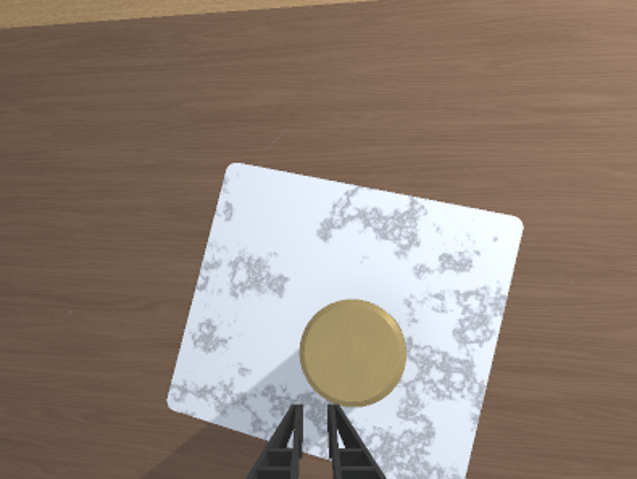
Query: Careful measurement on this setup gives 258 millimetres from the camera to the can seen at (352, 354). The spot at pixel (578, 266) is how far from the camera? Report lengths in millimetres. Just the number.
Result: 353
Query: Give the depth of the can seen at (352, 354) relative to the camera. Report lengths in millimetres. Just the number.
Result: 258
